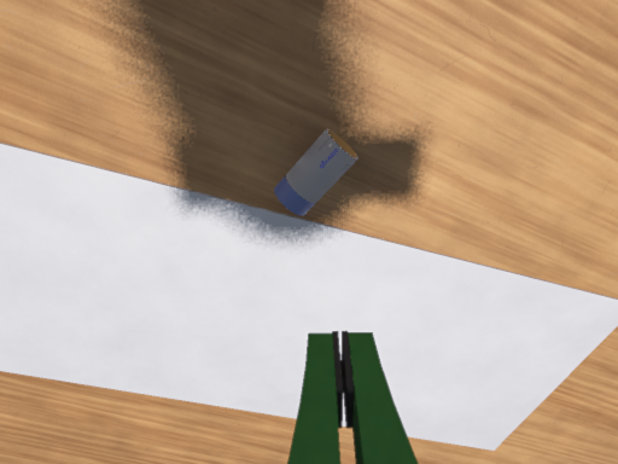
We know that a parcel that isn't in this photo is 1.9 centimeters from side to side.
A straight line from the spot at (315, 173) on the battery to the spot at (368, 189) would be 5 centimeters long.
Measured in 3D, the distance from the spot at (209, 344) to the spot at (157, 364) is 5.5 centimeters.
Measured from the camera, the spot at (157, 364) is 33.8 centimeters away.
